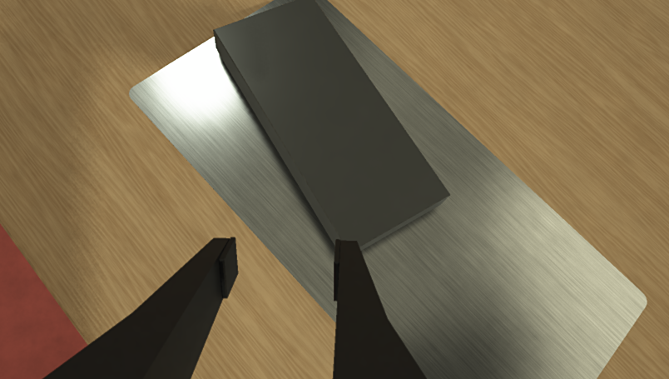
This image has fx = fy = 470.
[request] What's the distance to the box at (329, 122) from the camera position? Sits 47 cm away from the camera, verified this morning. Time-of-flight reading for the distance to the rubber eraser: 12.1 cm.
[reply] 47 cm.
